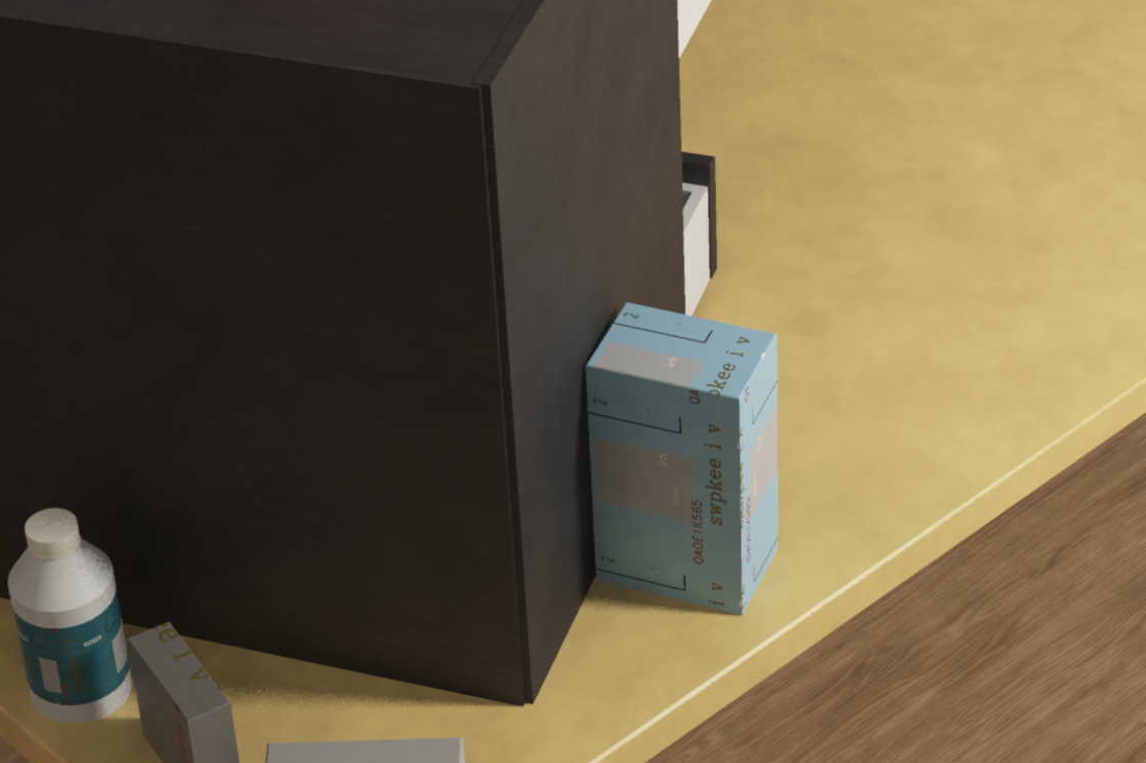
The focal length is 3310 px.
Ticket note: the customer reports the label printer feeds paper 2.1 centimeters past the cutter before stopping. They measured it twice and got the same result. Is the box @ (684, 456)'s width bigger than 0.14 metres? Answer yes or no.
no
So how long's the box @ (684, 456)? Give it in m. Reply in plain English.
0.18 metres, roughly.
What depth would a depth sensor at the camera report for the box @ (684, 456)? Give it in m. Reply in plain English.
Somewhere near 1.93 metres.
